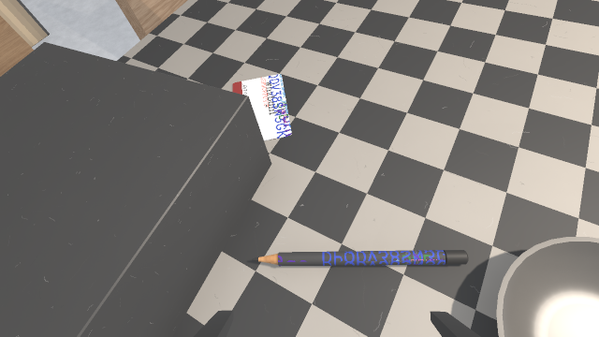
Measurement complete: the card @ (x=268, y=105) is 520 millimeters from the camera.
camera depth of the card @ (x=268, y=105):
520 millimeters
